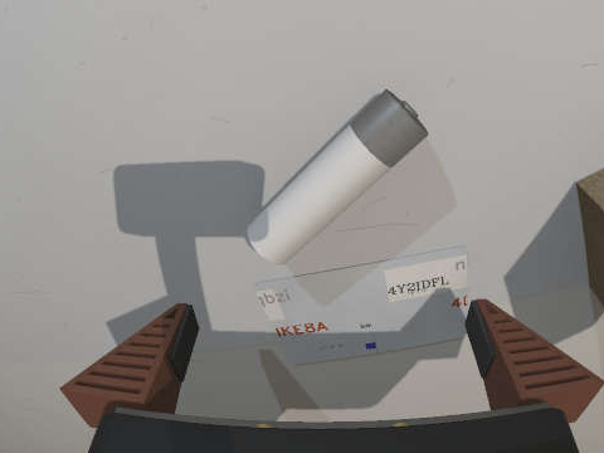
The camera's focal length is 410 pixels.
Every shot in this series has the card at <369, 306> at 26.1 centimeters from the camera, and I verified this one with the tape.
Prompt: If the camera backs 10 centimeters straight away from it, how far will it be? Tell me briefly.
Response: It works out to 36.1 centimeters.

